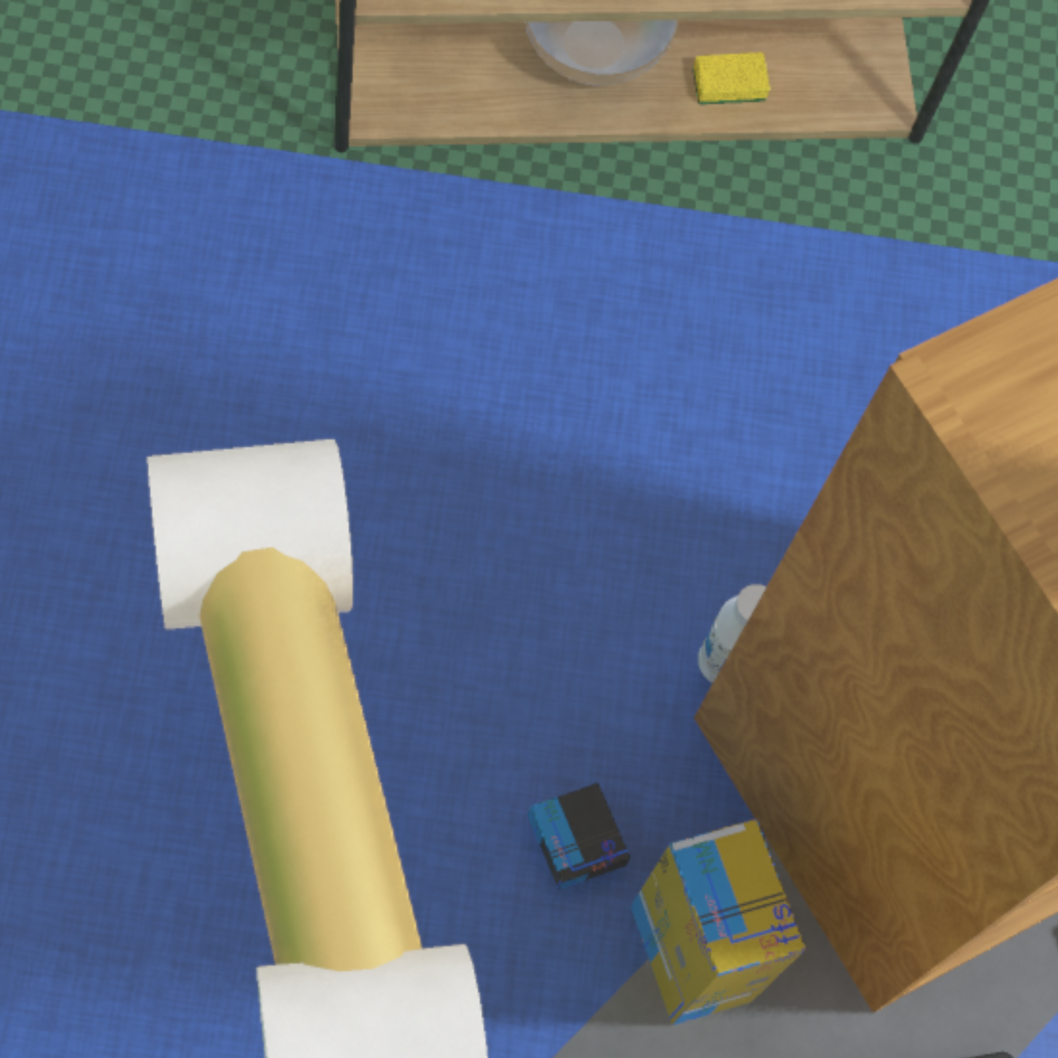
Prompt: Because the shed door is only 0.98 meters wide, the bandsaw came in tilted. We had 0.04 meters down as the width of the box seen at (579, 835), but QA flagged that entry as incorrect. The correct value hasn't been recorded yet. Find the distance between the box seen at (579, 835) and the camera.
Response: Somewhere near 1.58 meters.

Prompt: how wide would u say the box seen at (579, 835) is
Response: It measures about 0.06 meters.

